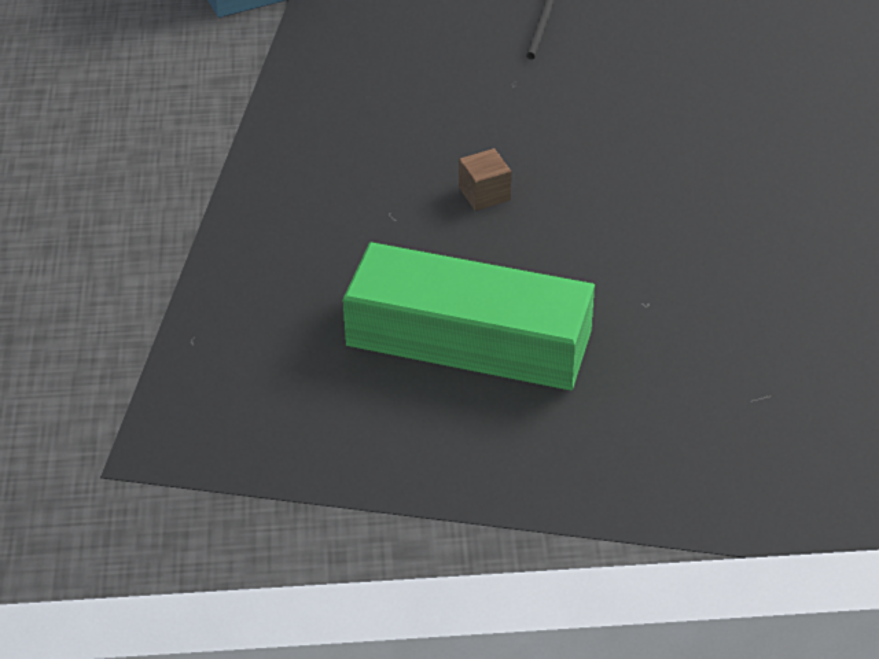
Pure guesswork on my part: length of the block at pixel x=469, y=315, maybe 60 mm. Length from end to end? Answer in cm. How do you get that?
Distance from the camera: about 81.7 cm
Opposite edges: (348, 290), (587, 338)
Span in the image = sqrt((587 - 348)^2 + (338 - 290)^2) = 244 px
Focal length: about 1730 px
True span = distance from the camera * span in the image / focal length = 81.7 * 244 / 1730 = 11.5 cm
